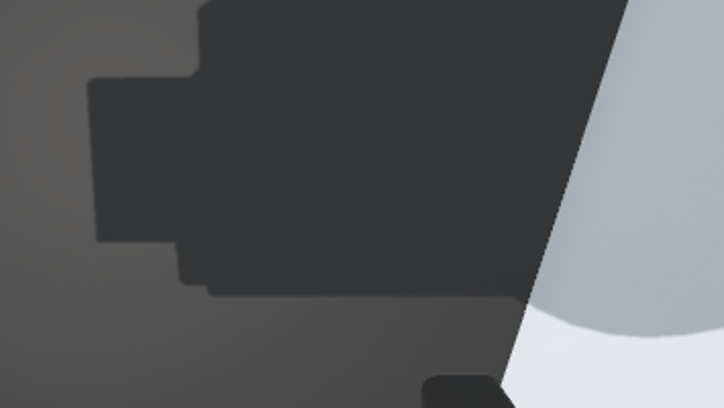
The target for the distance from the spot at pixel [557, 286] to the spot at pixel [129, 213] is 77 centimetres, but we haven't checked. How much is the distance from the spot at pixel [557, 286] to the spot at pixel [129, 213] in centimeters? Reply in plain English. In the real scene, the spot at pixel [557, 286] and the spot at pixel [129, 213] are separated by 8.3cm, point to point.
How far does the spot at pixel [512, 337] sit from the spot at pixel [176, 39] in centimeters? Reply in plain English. A straight line from the spot at pixel [176, 39] to the spot at pixel [512, 337] would be 8.5cm long.
